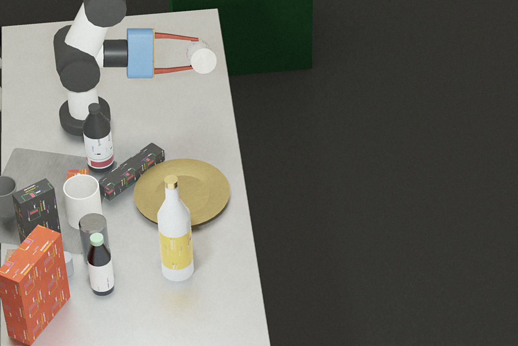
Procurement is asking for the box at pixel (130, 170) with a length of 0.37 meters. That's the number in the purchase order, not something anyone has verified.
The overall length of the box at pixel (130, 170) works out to 0.2 meters.
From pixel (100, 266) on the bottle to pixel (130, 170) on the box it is 0.39 meters.
